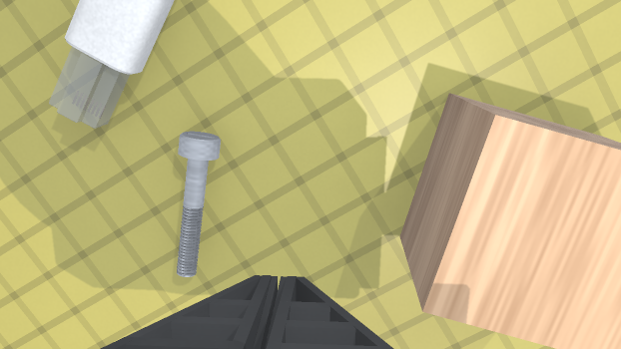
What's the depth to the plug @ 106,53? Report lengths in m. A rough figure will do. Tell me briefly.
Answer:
The camera is 0.11 m from the plug @ 106,53.
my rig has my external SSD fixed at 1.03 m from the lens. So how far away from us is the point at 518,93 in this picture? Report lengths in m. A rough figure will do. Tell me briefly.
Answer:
The depth is 0.12 m.
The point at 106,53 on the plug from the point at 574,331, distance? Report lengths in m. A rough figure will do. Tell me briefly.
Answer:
Looks like 0.11 m.
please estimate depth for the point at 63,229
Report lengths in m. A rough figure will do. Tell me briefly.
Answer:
Looks like 0.13 m.
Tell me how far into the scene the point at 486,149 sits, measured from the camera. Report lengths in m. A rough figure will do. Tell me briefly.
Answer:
The camera is 0.09 m from the point at 486,149.
